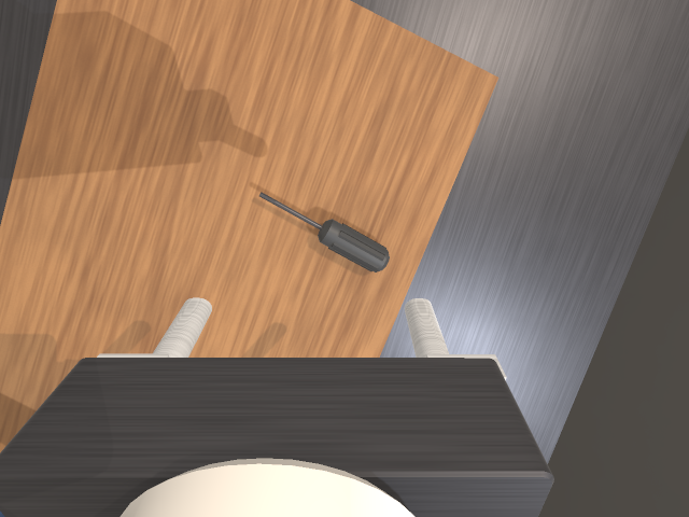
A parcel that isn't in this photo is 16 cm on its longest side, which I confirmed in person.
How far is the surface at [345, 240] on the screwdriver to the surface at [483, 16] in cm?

16.5 cm

